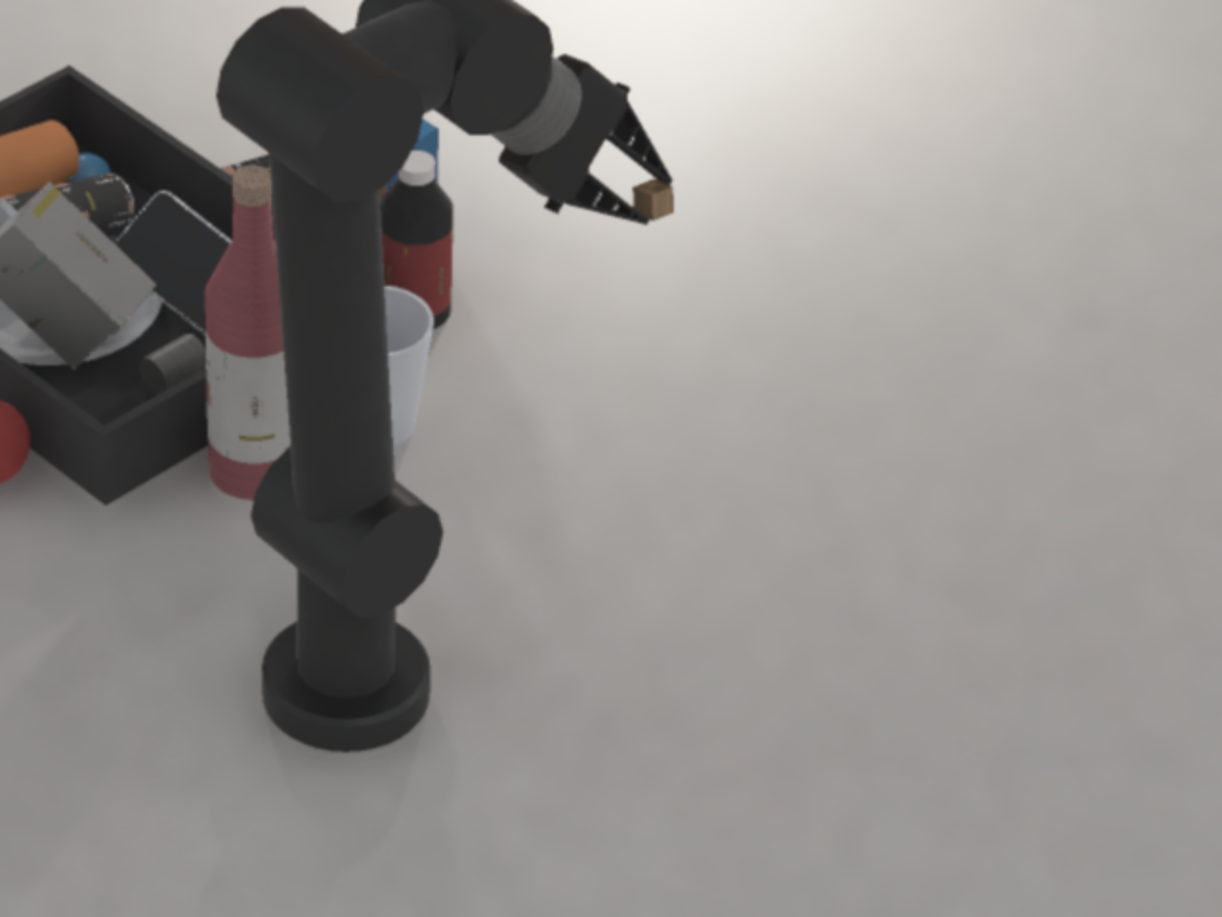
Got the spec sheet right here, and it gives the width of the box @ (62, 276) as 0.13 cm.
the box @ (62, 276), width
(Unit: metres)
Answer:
0.13 cm can't be right. It looks like about 0.13 metres.
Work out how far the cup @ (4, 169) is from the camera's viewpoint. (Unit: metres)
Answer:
~4.09 metres
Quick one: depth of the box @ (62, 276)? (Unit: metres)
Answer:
~3.94 metres
